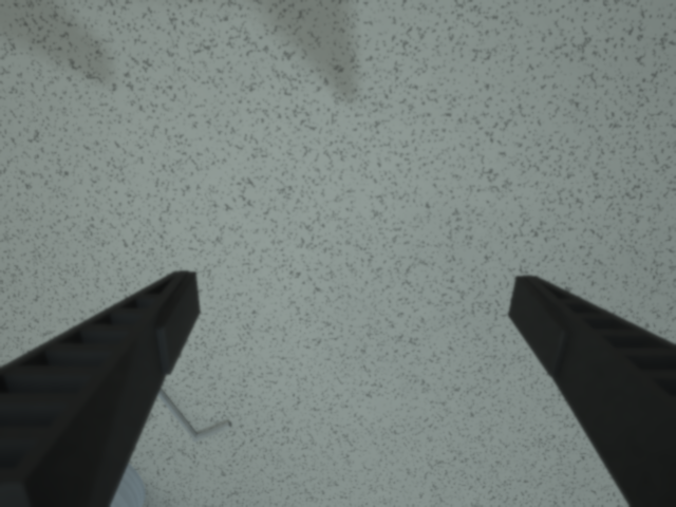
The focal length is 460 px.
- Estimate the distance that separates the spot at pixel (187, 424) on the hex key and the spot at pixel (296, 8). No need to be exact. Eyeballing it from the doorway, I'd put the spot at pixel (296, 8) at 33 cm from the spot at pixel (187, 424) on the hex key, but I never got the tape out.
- 25 cm
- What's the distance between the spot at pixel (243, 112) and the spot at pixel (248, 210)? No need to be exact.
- 5 cm
